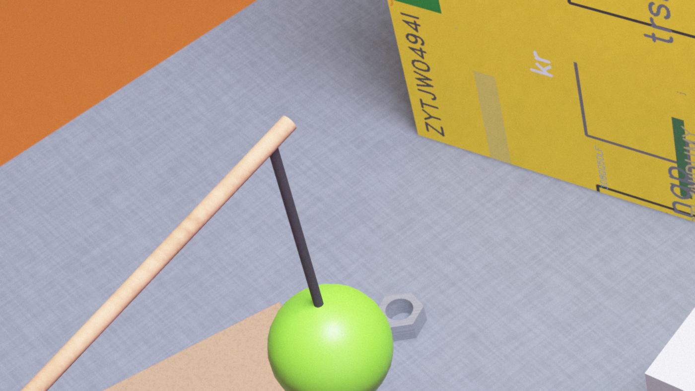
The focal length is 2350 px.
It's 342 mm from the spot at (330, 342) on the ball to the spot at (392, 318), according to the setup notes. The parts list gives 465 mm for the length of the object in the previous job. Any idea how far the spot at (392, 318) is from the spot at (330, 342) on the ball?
342 mm
